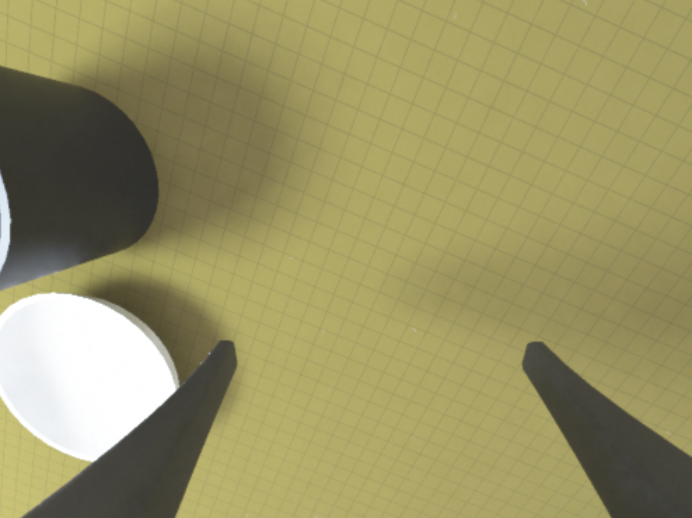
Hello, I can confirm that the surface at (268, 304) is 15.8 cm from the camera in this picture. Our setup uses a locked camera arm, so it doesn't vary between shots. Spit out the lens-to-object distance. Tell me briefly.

No need to estimate: it's 15.8 cm.

